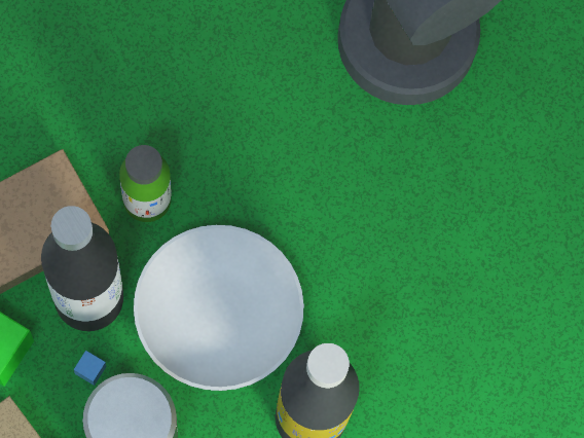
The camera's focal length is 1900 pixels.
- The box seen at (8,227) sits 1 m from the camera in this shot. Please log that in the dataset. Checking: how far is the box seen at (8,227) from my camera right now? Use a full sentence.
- The camera is separated from the box seen at (8,227) by 1 m.
